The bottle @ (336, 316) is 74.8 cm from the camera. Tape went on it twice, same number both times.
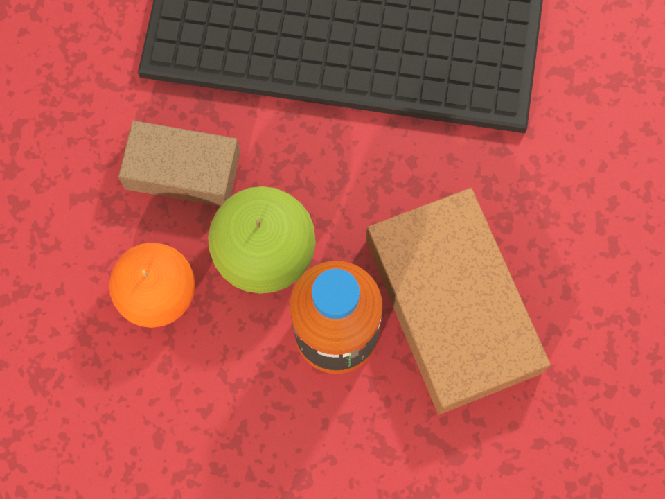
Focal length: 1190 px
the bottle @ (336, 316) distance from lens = 74.8 cm
